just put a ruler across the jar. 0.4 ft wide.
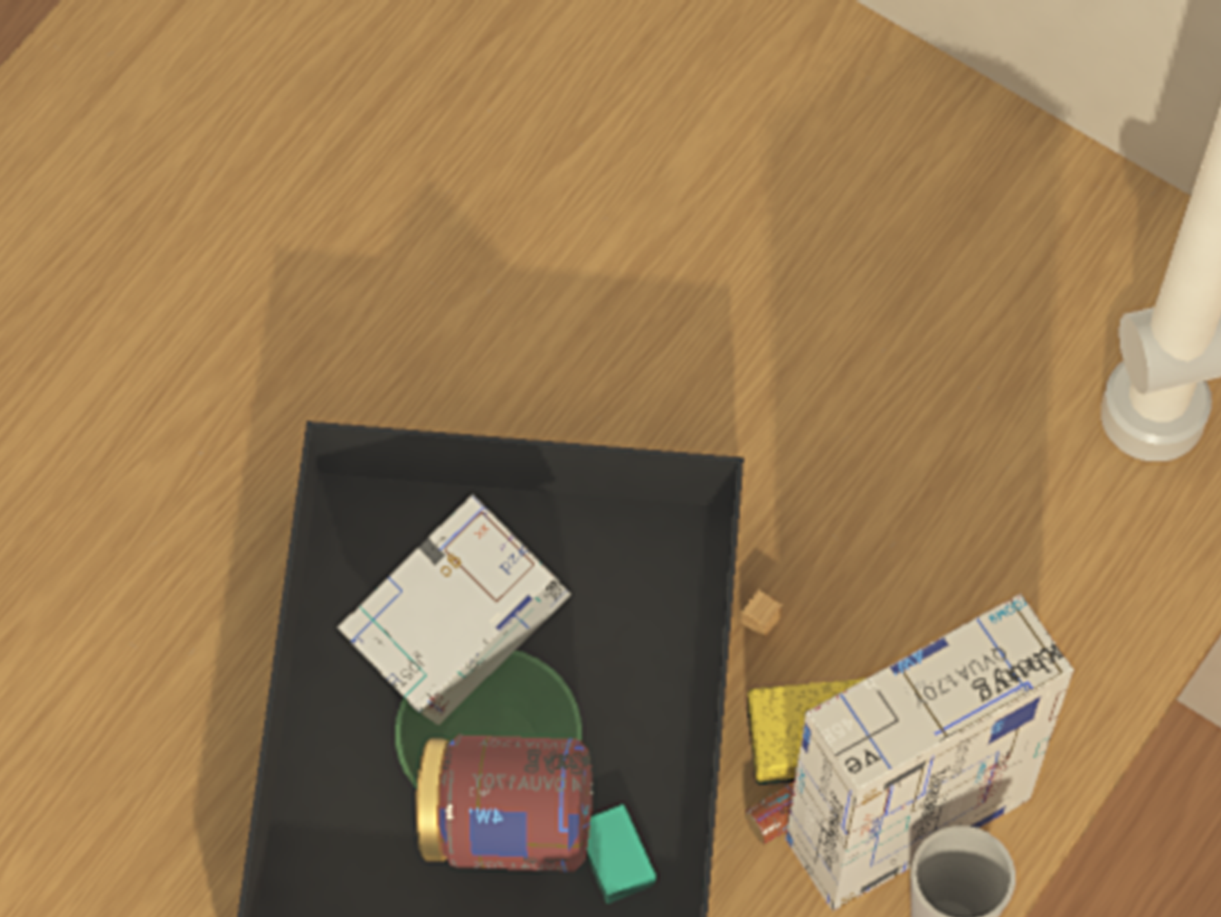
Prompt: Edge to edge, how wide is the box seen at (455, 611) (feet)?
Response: about 0.5 ft

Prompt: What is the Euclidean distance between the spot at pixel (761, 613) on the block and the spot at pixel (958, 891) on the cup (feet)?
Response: about 0.9 ft

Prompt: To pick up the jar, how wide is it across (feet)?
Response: 0.4 ft

